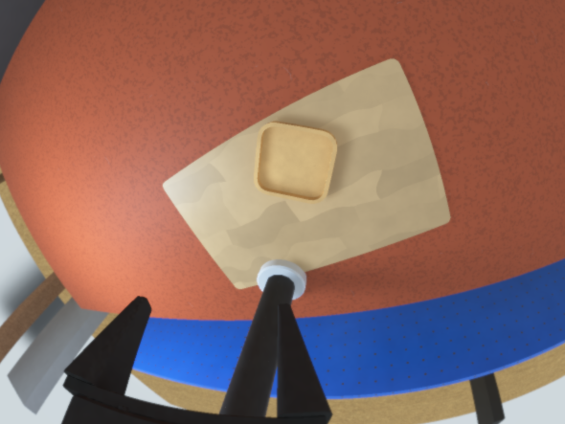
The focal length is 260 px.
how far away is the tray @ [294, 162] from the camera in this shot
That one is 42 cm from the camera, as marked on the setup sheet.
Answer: I'll go with the given 42 cm.
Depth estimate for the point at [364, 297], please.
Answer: That's 53.9 cm.
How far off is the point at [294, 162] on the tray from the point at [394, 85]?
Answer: It comes to 20.5 cm.
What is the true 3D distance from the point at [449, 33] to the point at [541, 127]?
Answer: 25.2 cm
